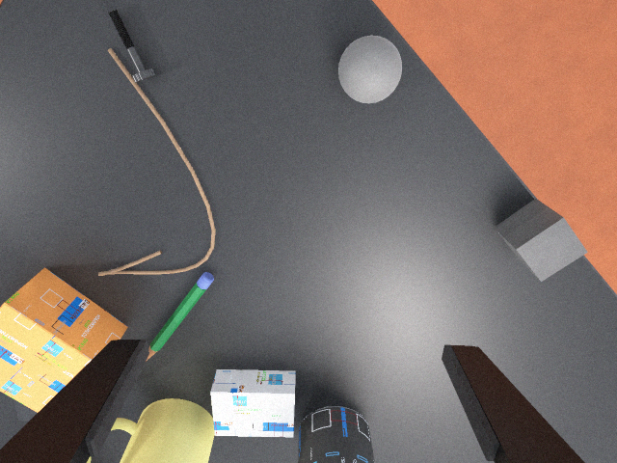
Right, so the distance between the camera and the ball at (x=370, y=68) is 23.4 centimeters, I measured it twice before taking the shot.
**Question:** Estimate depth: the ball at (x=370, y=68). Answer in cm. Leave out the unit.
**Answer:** 23.4

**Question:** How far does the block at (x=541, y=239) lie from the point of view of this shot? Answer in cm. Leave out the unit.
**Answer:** 28.5

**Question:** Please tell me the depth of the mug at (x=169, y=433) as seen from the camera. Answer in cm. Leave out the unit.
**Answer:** 36.9

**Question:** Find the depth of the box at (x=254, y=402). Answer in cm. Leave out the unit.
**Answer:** 36.6

